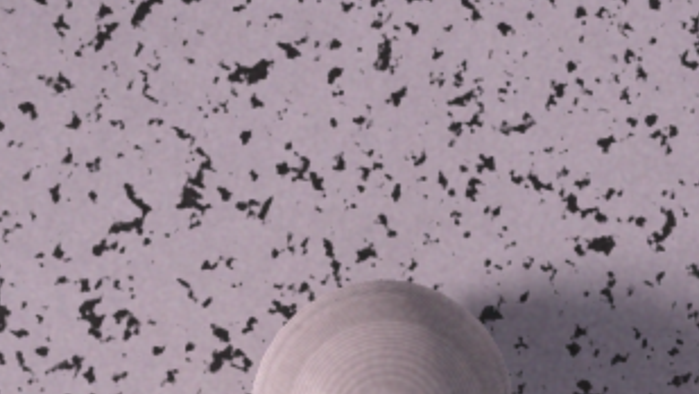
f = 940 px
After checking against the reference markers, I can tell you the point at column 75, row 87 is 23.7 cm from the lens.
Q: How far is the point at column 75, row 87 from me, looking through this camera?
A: 23.7 cm
